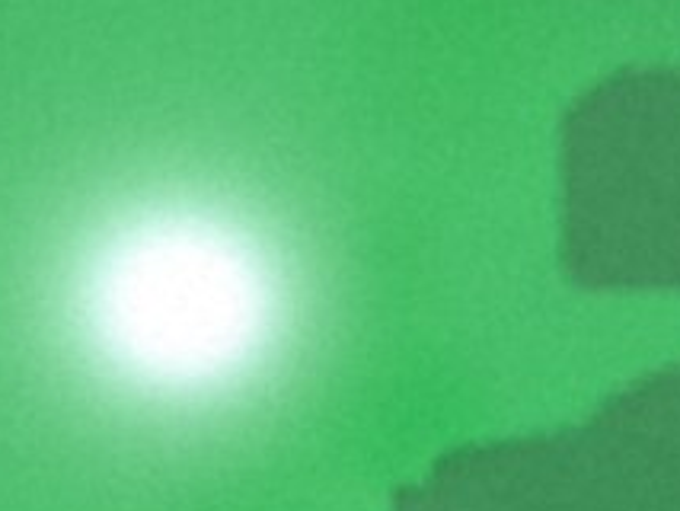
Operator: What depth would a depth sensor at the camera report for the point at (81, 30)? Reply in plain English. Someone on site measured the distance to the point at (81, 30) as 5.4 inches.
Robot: The answer is 5.4 inches.
